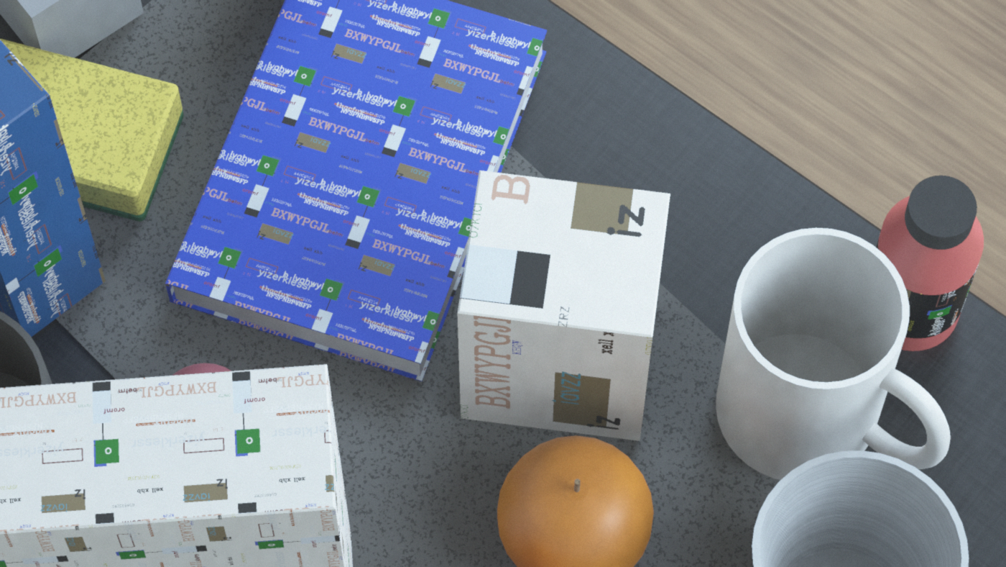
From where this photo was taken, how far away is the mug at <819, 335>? It's about 1.36m away.
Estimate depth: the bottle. Close to 1.29m.
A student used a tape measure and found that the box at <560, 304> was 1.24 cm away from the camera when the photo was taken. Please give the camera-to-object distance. Roughly 1.24m. The 1.24 cm figure must have the wrong number or unit.
